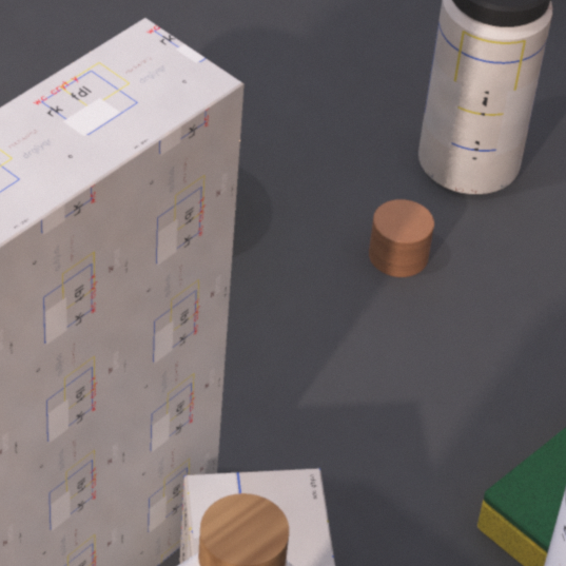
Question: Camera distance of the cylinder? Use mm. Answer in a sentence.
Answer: The camera is separated from the cylinder by 1192 mm.

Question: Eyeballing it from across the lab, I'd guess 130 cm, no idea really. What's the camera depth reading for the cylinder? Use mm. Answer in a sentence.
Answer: The depth of the cylinder is 1192 mm.

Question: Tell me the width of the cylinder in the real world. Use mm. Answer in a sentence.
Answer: The true width of the cylinder is 34 mm.

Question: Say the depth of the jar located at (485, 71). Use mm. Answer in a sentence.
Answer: Relative to the camera, the jar located at (485, 71) sits at a depth of 1185 mm.

